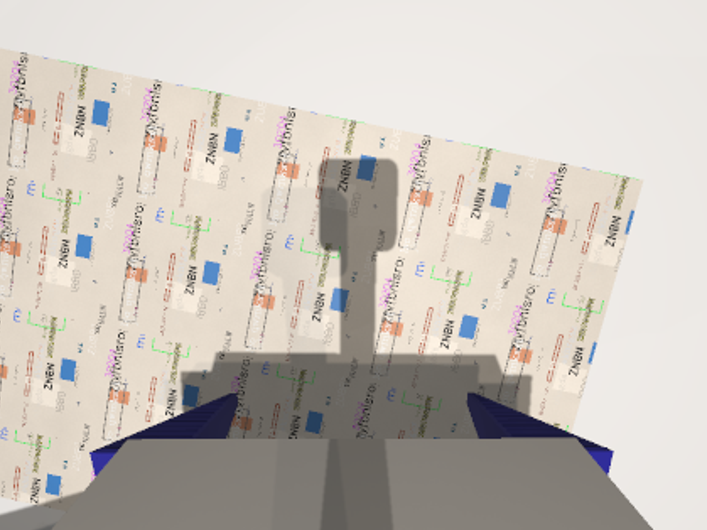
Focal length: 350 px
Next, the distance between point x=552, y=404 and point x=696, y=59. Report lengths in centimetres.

15.8

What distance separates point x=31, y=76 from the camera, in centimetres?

15.5

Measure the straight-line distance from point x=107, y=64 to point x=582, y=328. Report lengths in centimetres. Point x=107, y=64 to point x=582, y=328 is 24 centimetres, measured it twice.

24

